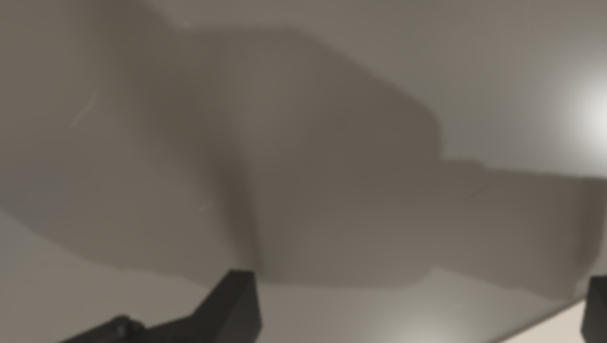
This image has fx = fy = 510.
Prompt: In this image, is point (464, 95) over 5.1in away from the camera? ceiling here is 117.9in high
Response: no

